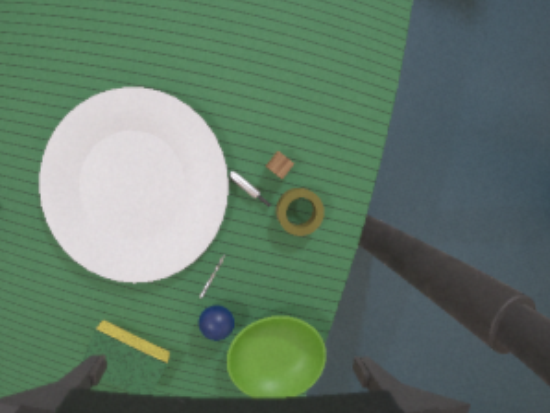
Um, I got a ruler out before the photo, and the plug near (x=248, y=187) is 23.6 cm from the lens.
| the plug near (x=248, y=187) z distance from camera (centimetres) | 23.6 |
